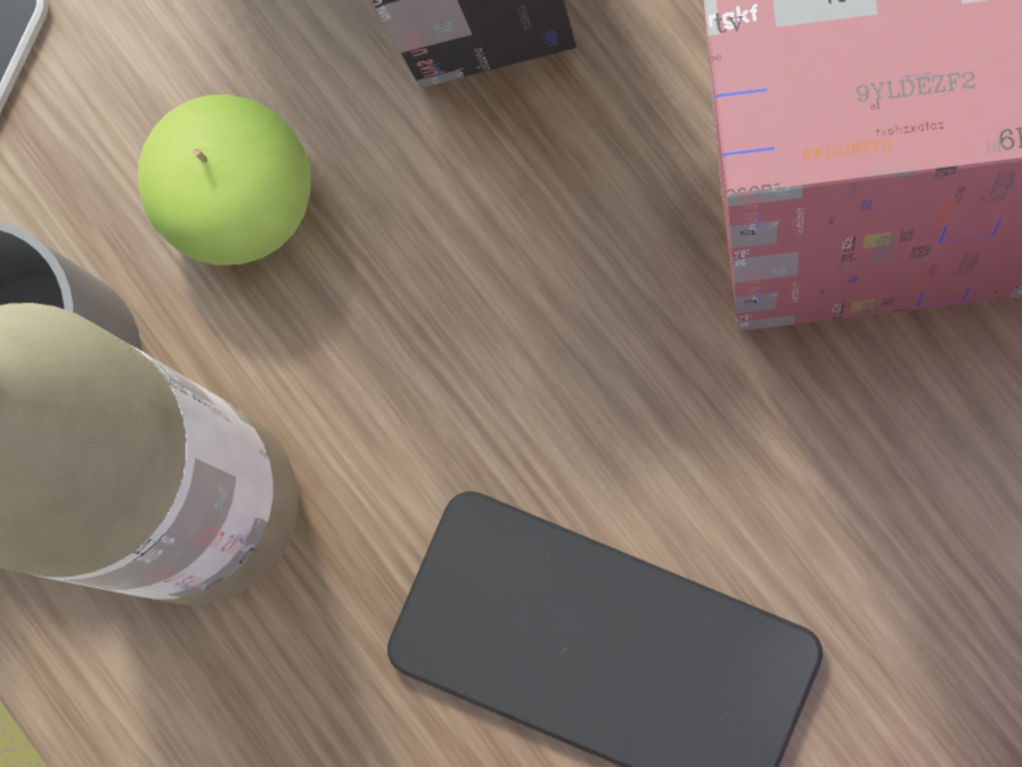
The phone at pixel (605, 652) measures 7.1 cm across.
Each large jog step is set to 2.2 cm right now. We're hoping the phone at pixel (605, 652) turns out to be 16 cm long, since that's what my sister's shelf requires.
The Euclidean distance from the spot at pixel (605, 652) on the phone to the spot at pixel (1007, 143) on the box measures 26.5 cm.
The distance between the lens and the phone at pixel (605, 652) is 75.6 cm.
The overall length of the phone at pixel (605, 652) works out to 14.8 cm.
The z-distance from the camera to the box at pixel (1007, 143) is 57.5 cm.
